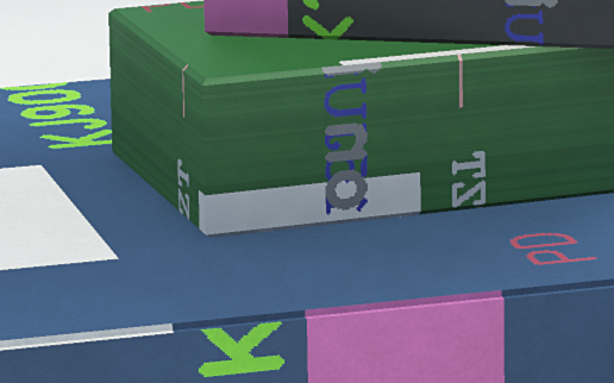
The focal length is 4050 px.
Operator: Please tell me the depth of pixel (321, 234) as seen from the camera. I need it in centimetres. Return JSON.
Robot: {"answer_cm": 59.9}
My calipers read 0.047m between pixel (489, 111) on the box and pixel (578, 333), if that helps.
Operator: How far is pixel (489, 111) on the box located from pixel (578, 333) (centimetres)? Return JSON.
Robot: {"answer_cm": 4.7}
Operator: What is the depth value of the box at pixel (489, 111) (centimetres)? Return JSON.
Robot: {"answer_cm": 61.2}
